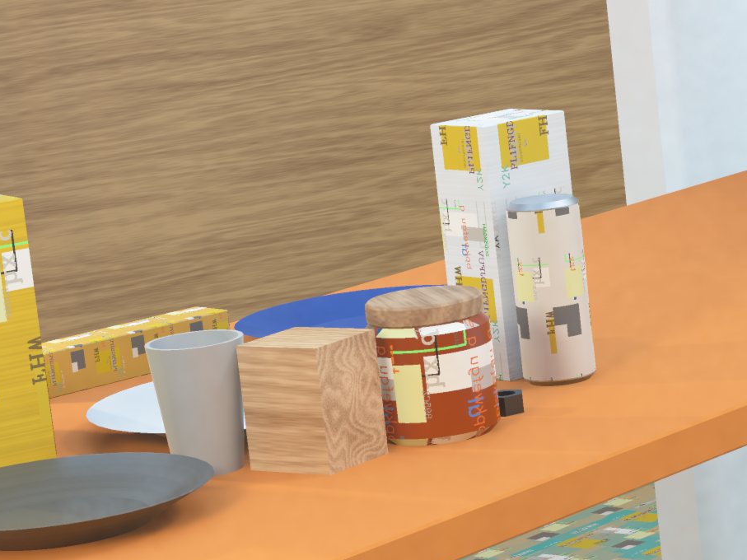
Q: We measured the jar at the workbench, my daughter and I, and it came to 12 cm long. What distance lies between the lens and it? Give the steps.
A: Actual size: about 12.0 cm (from the question)
Opposite edges: (423, 288), (442, 443)
Size in pixels = sqrt((442 - 423)^2 + (443 - 288)^2) = 156 px
Focal length: about 3290 px
Distance from the camera = focal length * actual size / size in pixels = 3290 * 12.0 / 156 = 253.1 cm
